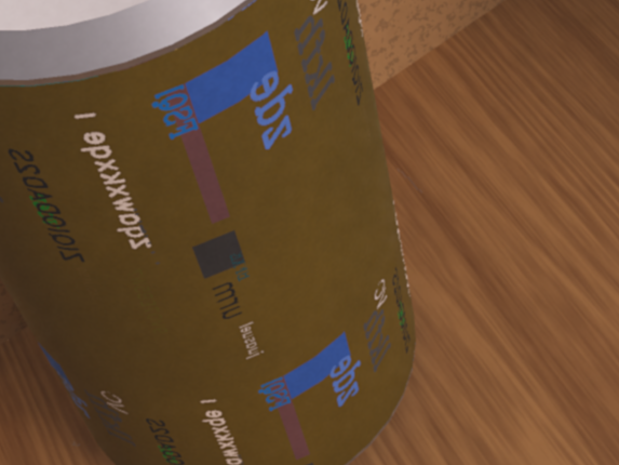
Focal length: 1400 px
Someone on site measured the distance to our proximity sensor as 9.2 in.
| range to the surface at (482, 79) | 12.1 in |
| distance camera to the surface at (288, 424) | 9.2 in |
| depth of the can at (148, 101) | 6.5 in |
